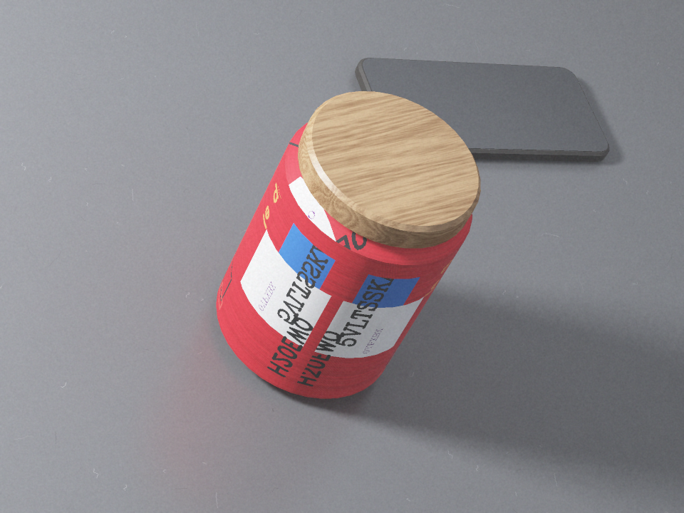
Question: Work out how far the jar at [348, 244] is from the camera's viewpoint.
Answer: 79.7 centimetres

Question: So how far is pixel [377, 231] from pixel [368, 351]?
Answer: 8.1 centimetres

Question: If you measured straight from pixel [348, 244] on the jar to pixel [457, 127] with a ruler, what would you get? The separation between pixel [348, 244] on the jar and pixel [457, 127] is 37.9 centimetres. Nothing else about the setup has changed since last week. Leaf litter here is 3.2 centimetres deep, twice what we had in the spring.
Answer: 37.9 centimetres

